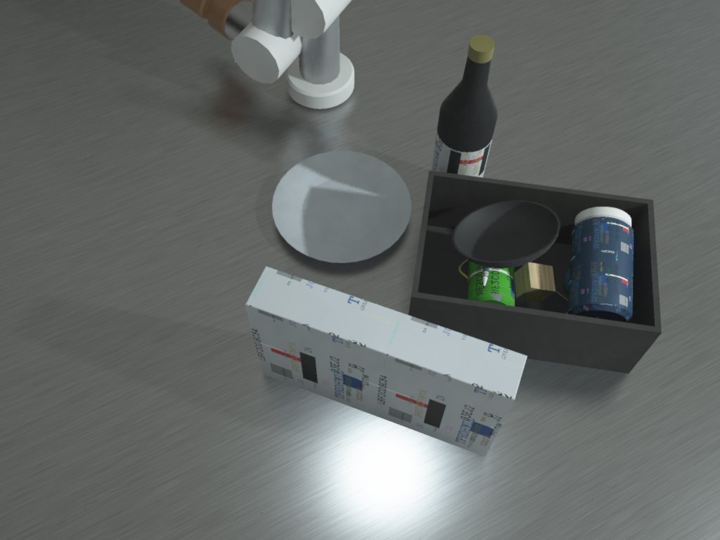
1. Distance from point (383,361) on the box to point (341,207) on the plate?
It's about 0.374m.
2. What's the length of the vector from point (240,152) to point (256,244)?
It's about 0.178m.
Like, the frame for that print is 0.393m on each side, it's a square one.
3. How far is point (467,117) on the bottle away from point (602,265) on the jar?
Close to 0.25m.
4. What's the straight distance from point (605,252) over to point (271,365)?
0.441m or so.
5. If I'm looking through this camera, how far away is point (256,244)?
It's about 1.071m away.
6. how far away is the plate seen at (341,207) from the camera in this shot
It's about 1.103m away.
